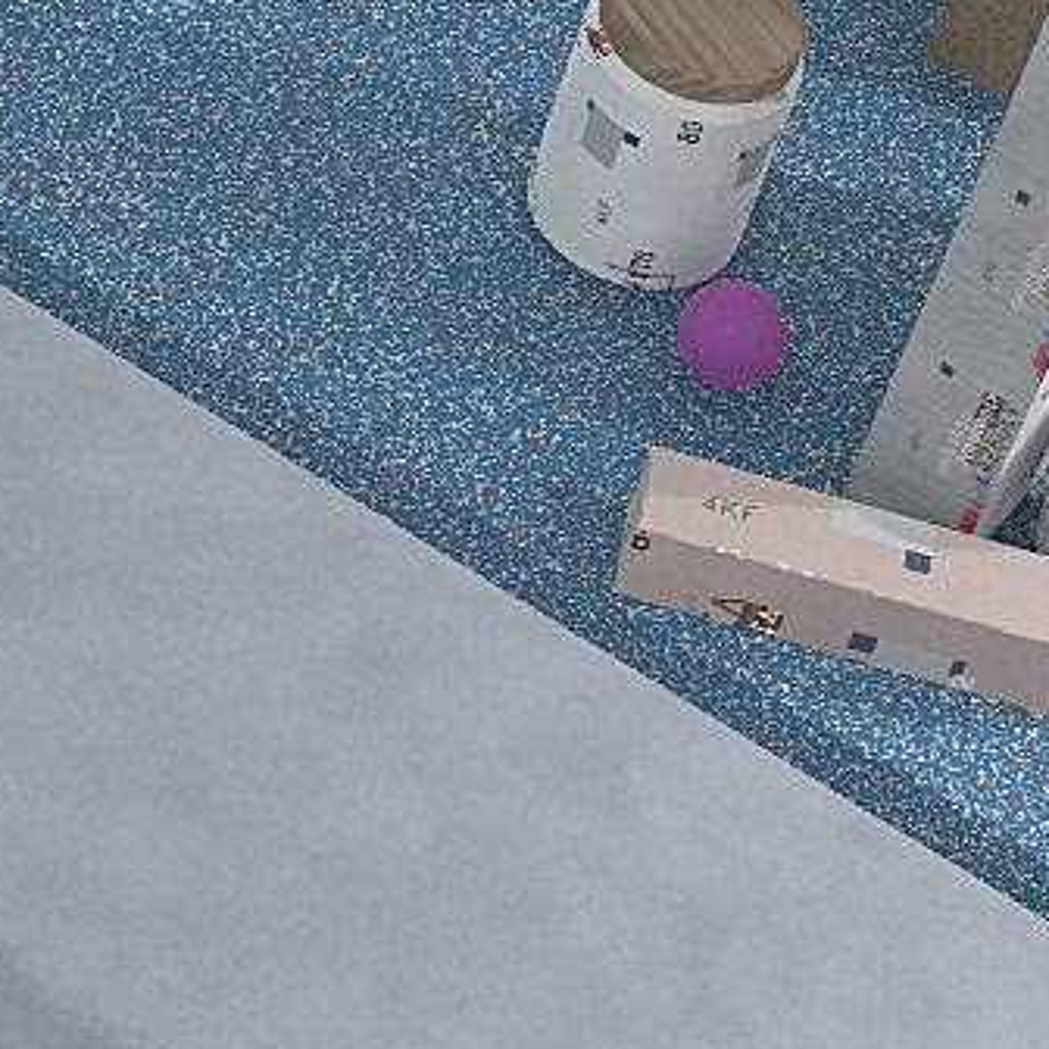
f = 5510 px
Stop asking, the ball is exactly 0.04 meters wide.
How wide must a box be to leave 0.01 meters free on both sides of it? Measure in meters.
0.06 meters
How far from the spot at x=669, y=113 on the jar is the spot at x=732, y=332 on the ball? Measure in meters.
~0.09 meters
